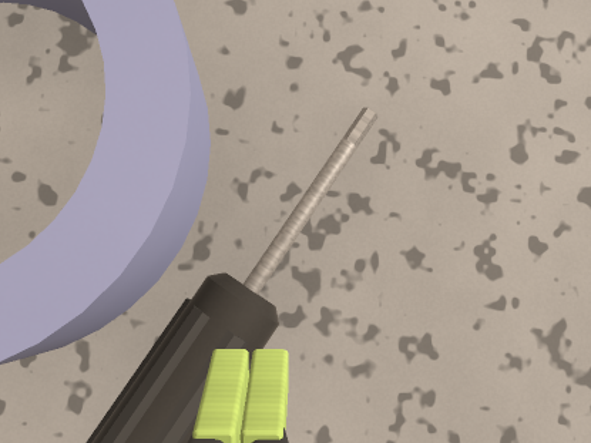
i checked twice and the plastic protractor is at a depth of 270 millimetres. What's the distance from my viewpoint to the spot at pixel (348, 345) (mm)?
185

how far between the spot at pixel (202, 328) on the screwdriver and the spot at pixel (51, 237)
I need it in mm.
42

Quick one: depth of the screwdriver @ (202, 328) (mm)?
164

